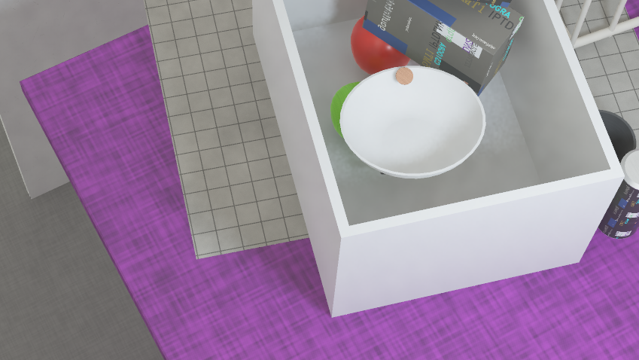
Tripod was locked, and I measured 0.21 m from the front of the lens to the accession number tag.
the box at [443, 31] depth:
1.49 m
